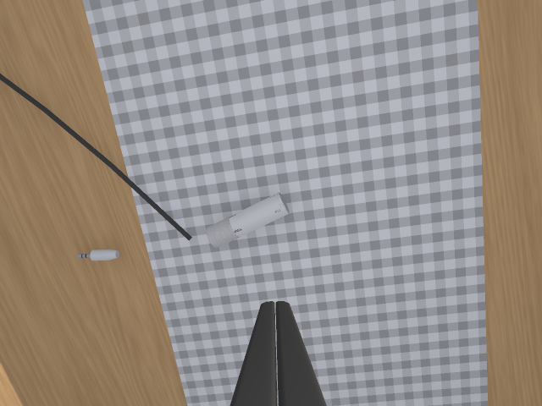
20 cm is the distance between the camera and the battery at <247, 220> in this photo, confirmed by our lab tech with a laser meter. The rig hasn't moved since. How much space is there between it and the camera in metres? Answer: 0.2 meters
